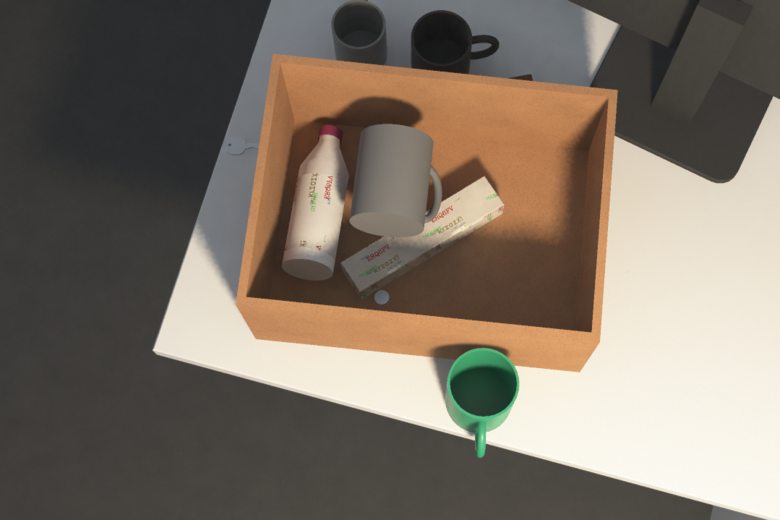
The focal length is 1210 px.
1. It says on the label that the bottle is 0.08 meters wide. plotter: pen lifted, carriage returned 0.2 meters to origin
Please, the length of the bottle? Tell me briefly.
0.27 meters.
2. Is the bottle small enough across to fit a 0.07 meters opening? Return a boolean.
false
